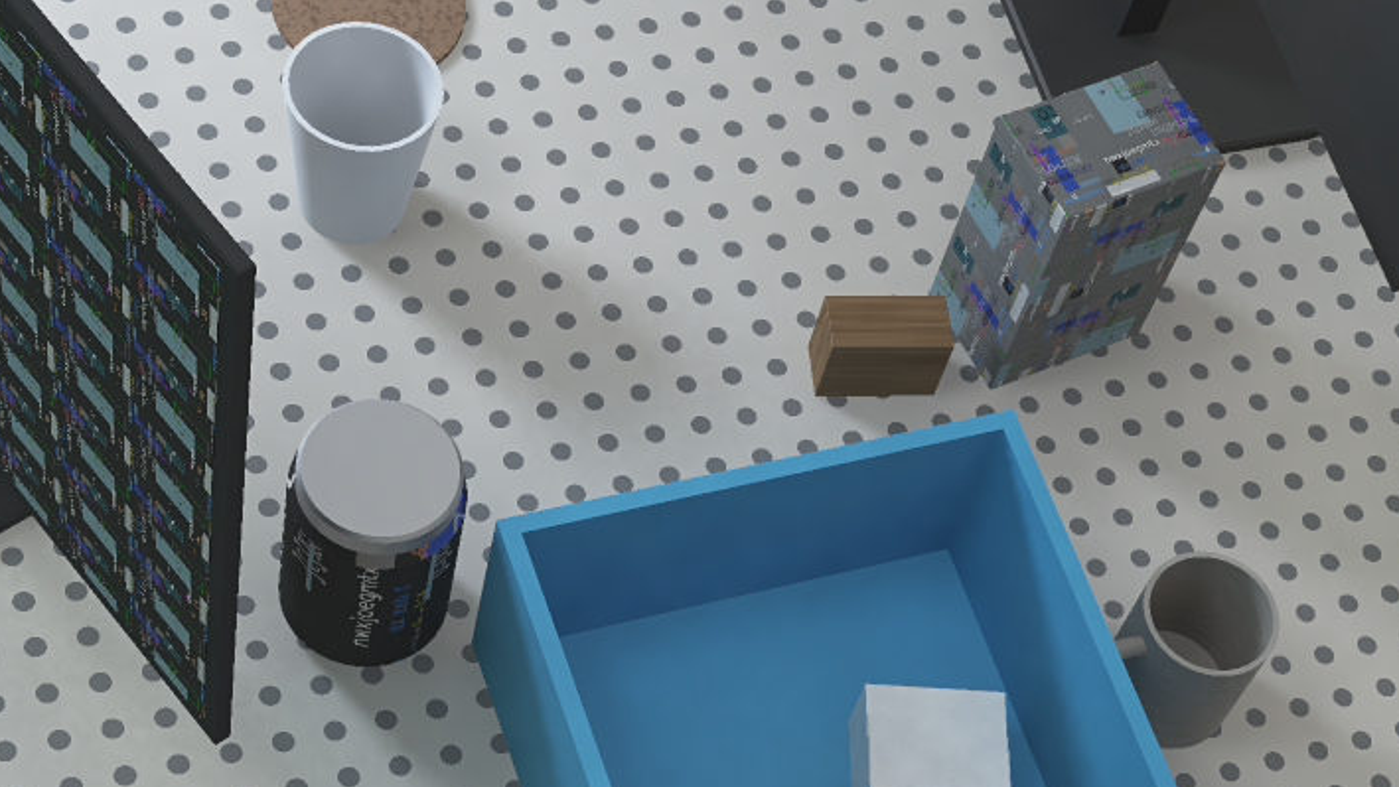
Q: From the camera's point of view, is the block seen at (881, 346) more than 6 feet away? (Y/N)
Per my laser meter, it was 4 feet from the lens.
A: N
